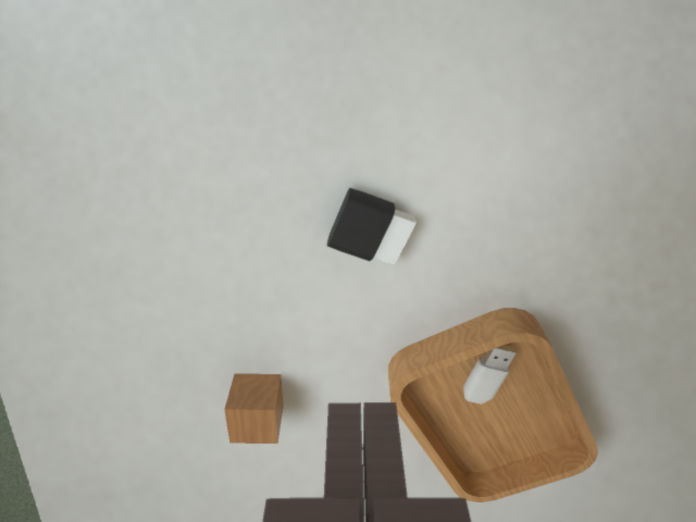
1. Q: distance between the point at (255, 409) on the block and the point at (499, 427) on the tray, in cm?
About 13.9 cm.
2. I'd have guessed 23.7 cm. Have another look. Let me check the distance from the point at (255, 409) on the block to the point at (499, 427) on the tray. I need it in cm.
About 13.9 cm.
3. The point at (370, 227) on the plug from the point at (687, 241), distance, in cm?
About 14.5 cm.
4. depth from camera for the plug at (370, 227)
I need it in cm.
About 20.9 cm.
